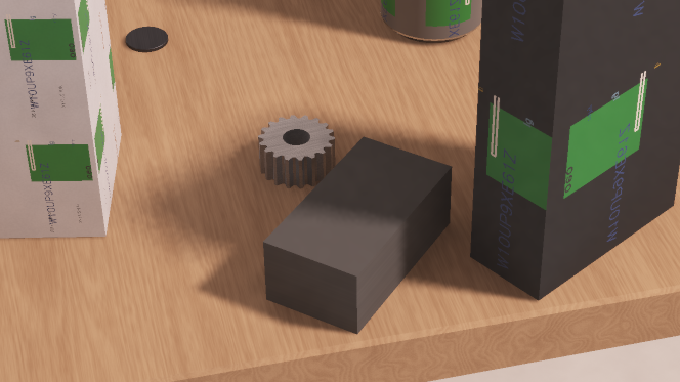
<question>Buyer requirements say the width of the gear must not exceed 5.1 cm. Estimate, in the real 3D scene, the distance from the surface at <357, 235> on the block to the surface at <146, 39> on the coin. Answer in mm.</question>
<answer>216 mm</answer>
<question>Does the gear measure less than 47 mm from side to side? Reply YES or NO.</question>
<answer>YES</answer>
